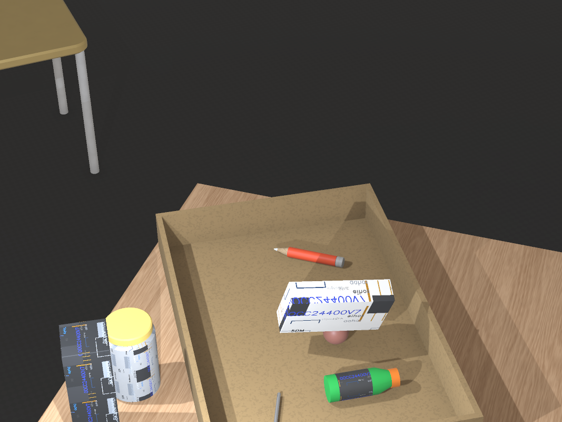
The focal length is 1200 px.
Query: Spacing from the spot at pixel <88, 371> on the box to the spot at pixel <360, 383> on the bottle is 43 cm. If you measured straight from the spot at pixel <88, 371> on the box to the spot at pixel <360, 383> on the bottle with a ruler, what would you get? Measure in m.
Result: 0.43
